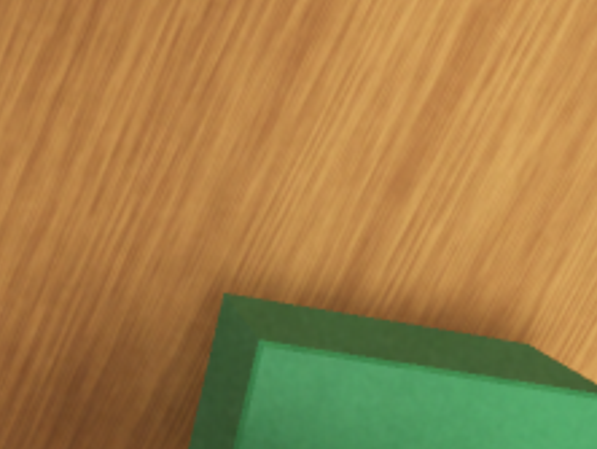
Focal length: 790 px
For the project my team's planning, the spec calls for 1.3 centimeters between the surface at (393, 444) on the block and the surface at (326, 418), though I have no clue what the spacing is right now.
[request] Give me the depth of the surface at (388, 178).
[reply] 17.2 centimeters.
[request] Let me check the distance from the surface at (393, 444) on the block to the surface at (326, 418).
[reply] 1.4 centimeters.
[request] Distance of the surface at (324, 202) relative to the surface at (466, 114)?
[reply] 3.5 centimeters.
